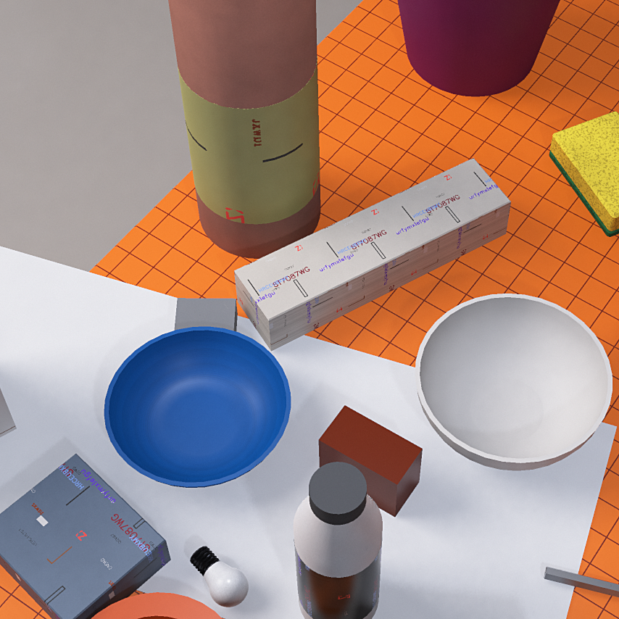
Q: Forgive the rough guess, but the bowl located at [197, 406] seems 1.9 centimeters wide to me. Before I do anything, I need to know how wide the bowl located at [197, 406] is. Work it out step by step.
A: Depth ≈ 85.4 cm
Endpoints: (104, 406), (290, 406)
Span in the image = 290 - 104 = 186 px
Focal length ≈ 1350 px
Physical span = depth × span in the image / focal length = 85.4 × 186 / 1350 = 11.8 cm
